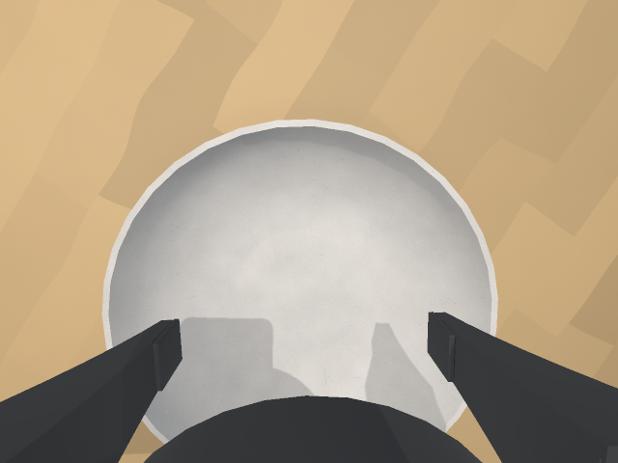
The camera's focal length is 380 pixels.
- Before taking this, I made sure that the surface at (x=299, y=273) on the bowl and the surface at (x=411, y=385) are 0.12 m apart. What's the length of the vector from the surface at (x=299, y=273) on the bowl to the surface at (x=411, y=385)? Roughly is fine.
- 0.12 m.
